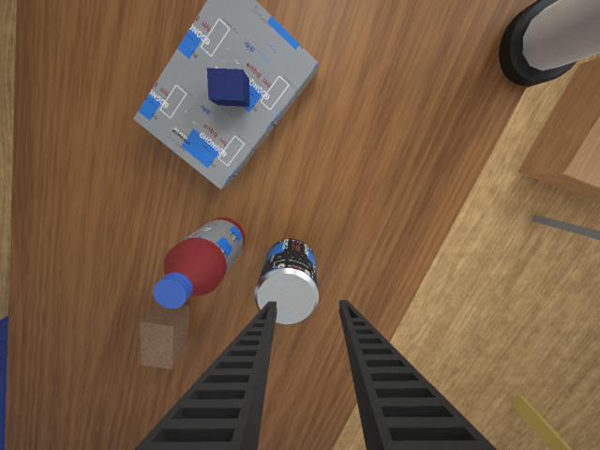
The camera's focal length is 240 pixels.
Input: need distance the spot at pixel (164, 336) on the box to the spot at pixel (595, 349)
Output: ~244.1 cm
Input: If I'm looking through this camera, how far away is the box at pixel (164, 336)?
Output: ~36 cm
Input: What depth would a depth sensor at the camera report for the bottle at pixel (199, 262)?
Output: ~24.8 cm
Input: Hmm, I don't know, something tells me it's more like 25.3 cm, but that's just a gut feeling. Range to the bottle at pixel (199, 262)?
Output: ~24.8 cm
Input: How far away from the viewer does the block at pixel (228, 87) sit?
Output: ~26 cm
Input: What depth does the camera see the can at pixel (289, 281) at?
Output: ~27.1 cm
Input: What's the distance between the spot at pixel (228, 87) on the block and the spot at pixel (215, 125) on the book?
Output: ~5.4 cm
